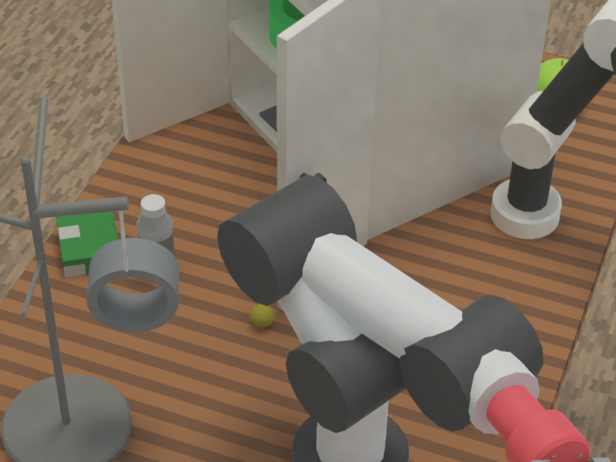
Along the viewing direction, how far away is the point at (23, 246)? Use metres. 3.14 meters.
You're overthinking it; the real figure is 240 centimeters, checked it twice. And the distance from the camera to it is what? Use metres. 2.4 meters.
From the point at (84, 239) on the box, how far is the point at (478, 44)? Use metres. 0.43 meters.
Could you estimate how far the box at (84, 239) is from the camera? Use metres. 1.49 meters.
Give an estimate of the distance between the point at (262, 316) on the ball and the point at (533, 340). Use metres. 0.33 meters.
